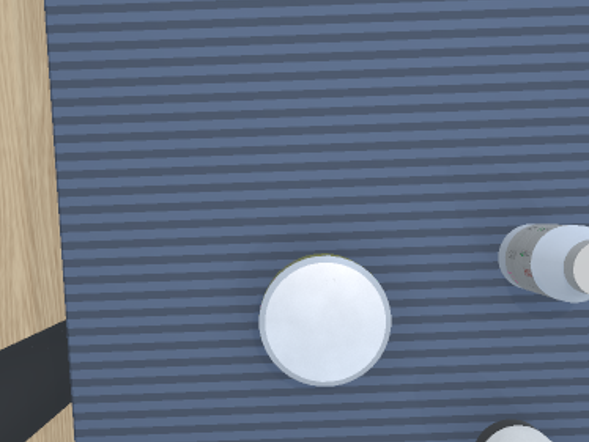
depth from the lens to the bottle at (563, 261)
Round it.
Approx. 37 centimetres.

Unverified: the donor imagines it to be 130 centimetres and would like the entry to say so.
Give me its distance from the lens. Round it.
Approx. 37 centimetres.

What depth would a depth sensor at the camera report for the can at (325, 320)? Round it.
Approx. 43 centimetres.

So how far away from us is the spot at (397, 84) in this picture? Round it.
Approx. 46 centimetres.

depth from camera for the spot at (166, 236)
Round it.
Approx. 46 centimetres.

